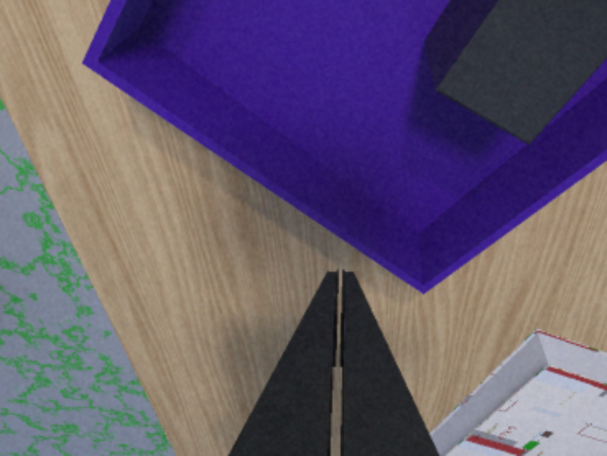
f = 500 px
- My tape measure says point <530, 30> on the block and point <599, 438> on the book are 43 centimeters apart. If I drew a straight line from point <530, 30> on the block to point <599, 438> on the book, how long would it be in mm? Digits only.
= 430
